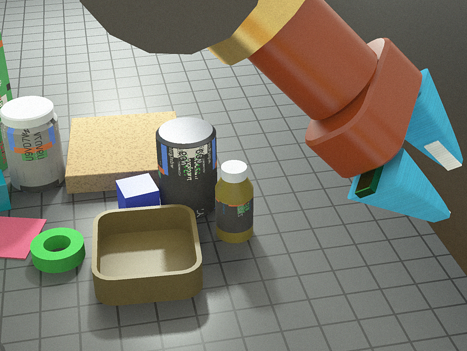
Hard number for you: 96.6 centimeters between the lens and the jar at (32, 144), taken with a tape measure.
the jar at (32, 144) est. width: 7.2 centimeters
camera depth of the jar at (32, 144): 96.6 centimeters
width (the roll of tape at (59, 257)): 6.1 centimeters
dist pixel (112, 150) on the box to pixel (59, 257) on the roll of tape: 22.7 centimeters
